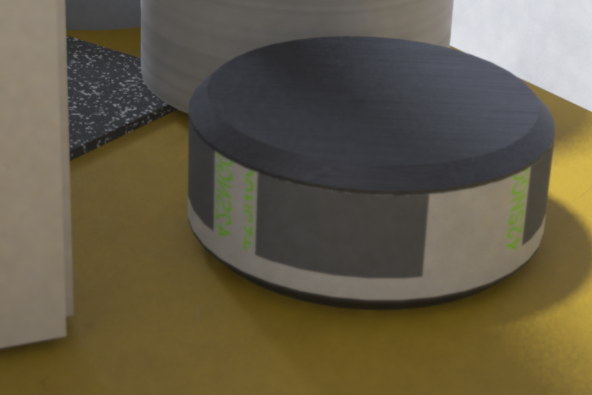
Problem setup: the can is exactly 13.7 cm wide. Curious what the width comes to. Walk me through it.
Actual size = 13.7 cm (given)
So the width is 13.7 cm.
